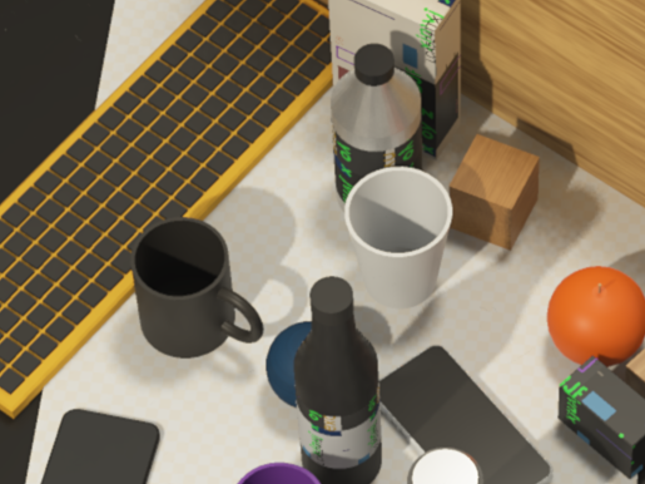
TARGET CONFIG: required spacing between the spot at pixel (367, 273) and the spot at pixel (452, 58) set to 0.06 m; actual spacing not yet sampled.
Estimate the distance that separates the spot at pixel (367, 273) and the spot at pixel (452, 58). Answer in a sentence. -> As the crow flies, the spot at pixel (367, 273) to the spot at pixel (452, 58) is 0.18 m.
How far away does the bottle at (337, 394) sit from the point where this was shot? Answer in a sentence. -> The range from the camera to the bottle at (337, 394) is 2.37 m.
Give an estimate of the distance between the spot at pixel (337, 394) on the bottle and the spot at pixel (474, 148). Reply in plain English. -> Straight-line distance, the spot at pixel (337, 394) on the bottle to the spot at pixel (474, 148): 0.3 m.
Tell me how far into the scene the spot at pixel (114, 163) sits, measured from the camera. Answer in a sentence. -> The spot at pixel (114, 163) has a depth from the camera of 2.63 m.
